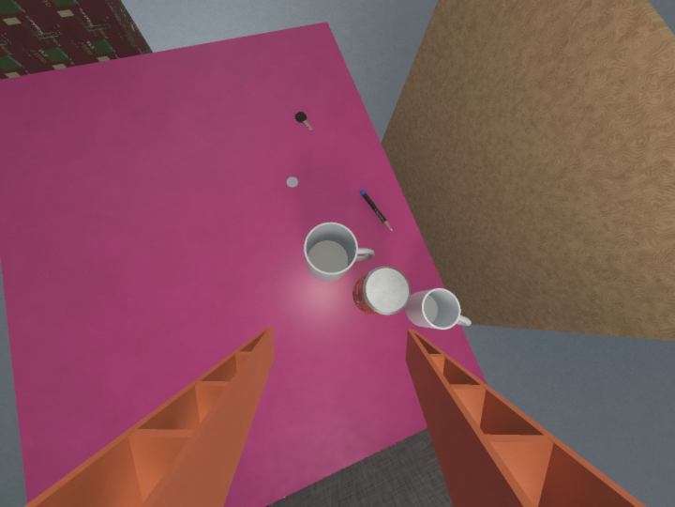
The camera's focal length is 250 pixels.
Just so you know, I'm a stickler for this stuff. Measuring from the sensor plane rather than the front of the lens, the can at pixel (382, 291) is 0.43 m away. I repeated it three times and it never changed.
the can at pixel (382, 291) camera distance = 0.43 m
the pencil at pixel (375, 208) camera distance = 0.59 m
